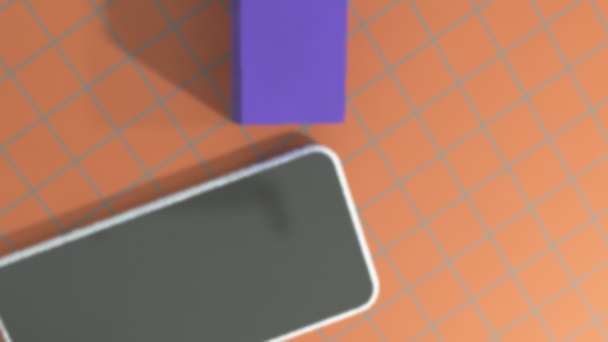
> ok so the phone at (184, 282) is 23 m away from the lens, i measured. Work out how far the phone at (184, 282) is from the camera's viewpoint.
About 22.8 cm, going by the photo. Is 23 m a typo?
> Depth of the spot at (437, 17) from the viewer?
24.9 cm
